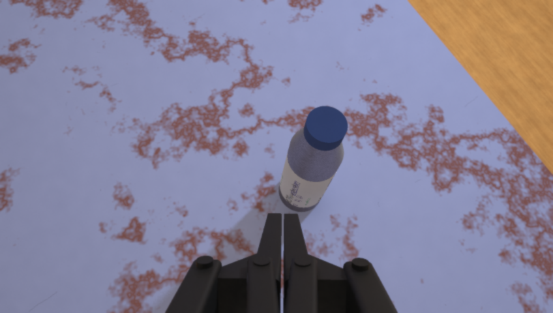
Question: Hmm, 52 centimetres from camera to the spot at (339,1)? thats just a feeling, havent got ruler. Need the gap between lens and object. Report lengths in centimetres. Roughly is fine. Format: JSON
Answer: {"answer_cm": 53}

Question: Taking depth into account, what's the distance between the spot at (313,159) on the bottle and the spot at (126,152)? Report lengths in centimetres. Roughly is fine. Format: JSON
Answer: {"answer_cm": 21}

